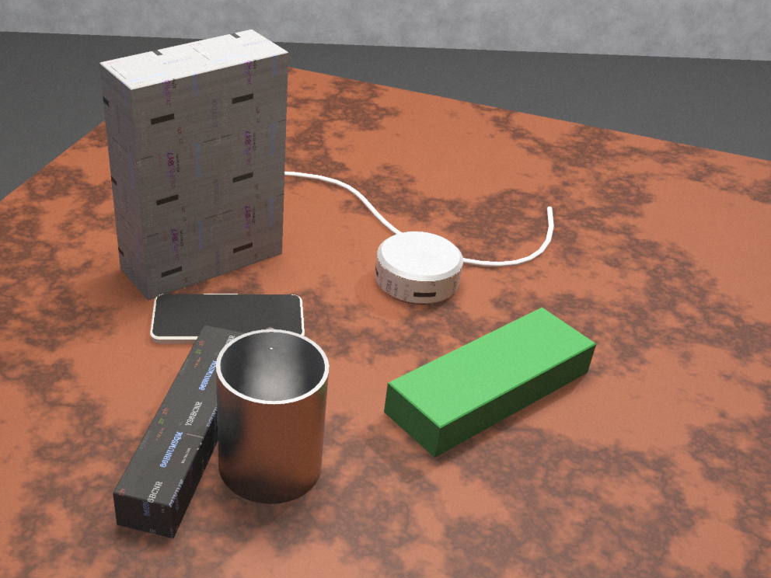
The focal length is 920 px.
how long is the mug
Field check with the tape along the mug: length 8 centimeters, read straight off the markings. 8 centimeters
